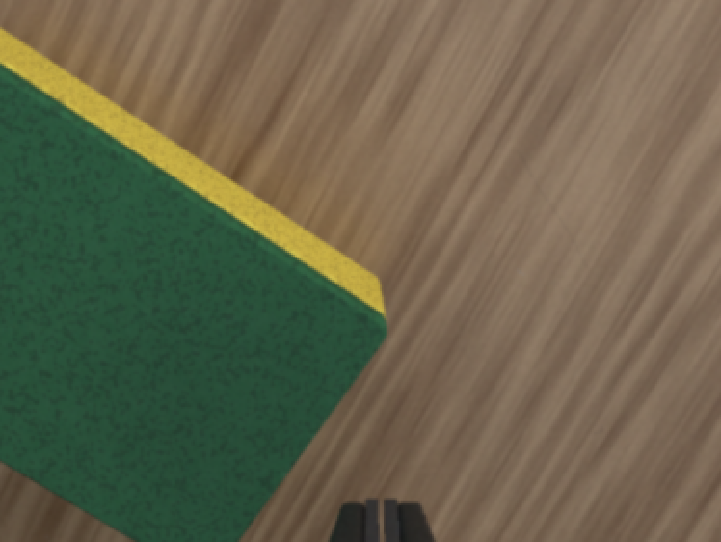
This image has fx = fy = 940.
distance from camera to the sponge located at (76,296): 18.7cm
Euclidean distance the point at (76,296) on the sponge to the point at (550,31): 11.8cm
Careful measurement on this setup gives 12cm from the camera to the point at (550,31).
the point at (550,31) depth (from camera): 12cm
